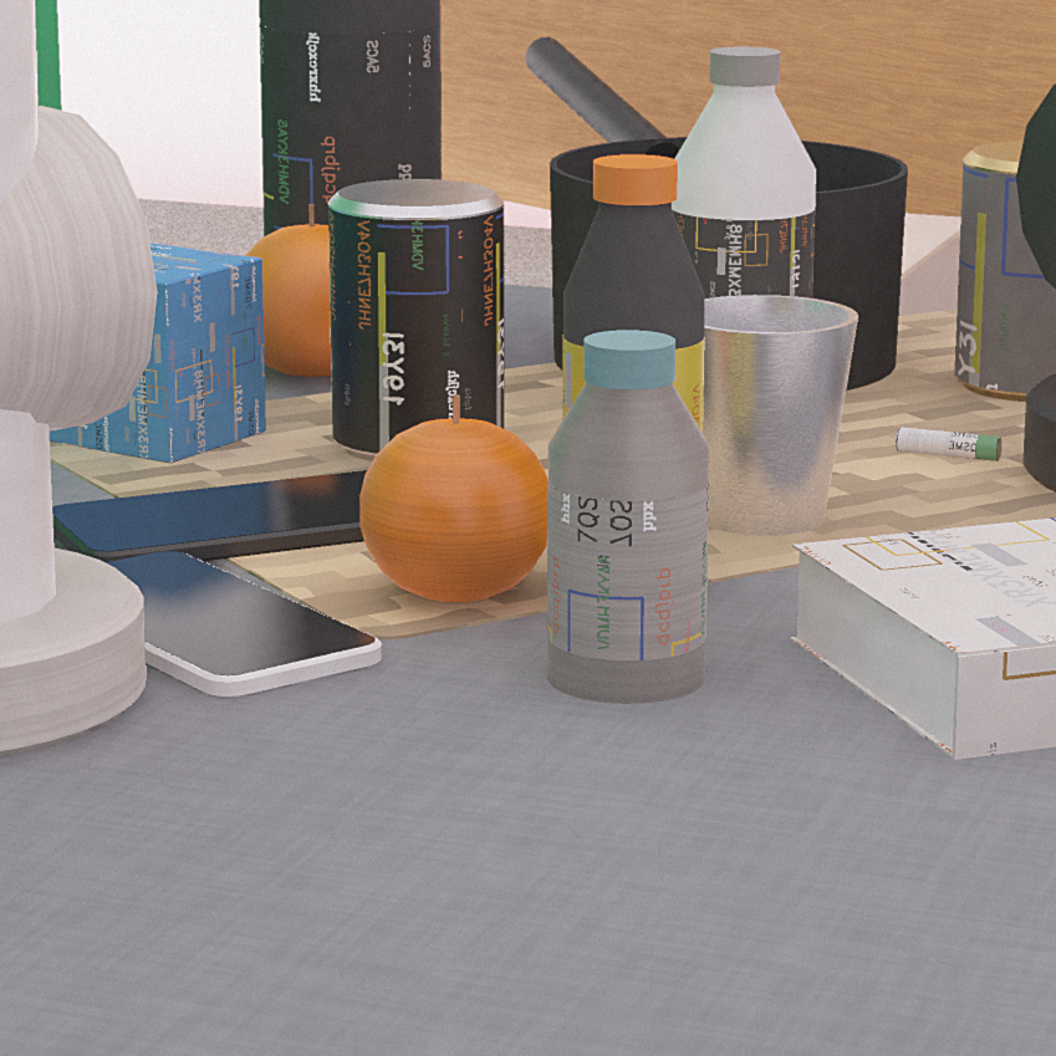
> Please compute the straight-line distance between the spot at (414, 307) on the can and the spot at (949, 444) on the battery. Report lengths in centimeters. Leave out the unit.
23.5
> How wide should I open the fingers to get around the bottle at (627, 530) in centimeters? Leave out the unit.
5.3
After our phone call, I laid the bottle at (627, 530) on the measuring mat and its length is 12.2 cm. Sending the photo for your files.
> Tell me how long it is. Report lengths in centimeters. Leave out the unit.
12.2
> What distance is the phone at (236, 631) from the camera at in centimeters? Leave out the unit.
106.6
